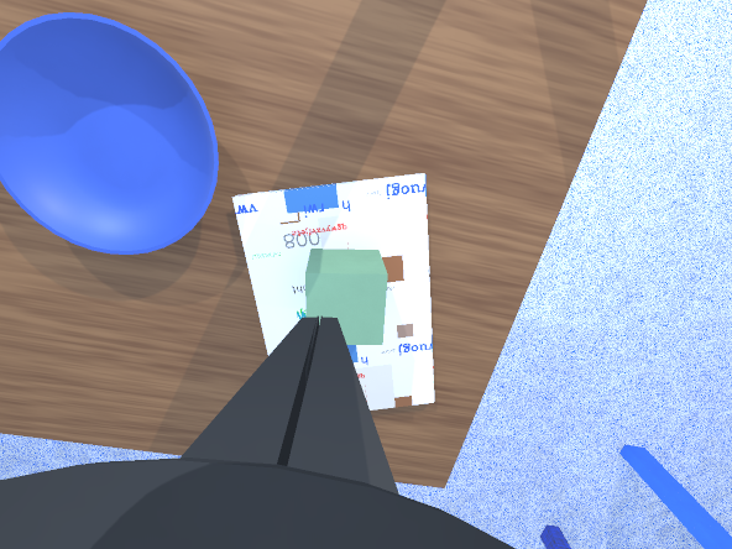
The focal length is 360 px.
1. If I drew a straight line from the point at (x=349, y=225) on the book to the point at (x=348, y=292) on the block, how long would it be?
around 66 mm
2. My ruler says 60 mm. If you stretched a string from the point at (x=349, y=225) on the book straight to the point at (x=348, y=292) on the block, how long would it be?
60 mm
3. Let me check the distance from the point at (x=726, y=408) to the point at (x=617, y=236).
around 855 mm
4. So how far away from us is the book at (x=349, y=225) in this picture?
around 268 mm
